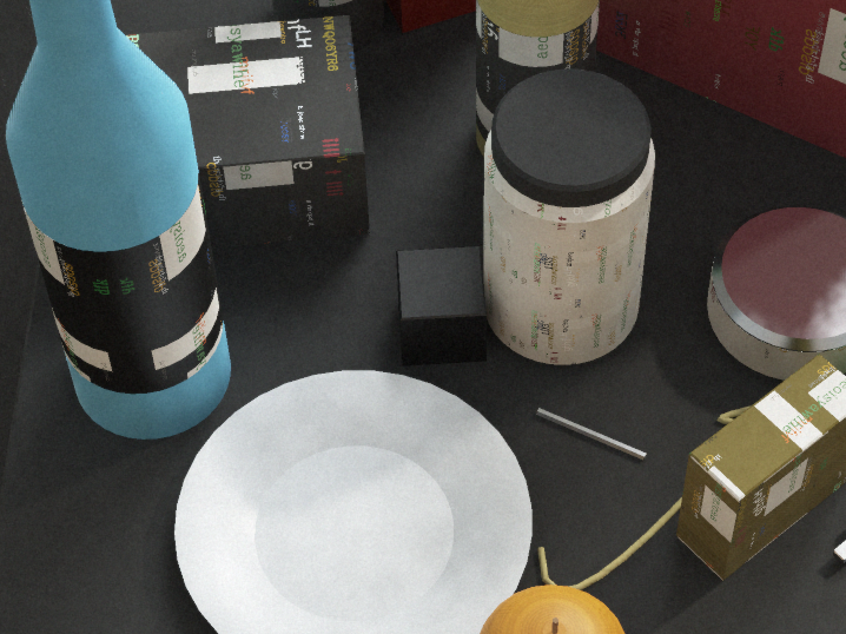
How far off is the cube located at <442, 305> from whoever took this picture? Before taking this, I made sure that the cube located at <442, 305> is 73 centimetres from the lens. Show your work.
Depth = 73.0 cm (as stated)
So the depth is 73.0 cm.
